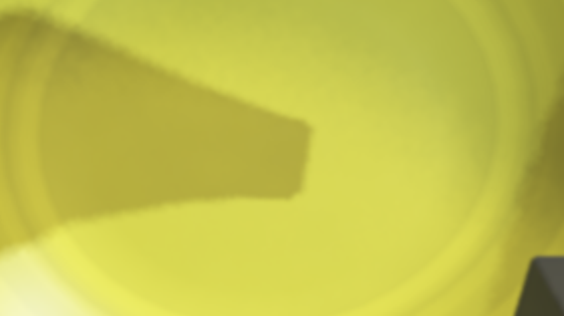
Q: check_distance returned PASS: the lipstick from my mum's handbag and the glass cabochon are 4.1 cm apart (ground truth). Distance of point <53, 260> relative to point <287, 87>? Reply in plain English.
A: Around 5.7 cm.
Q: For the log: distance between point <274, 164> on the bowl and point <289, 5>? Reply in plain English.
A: ~3 cm
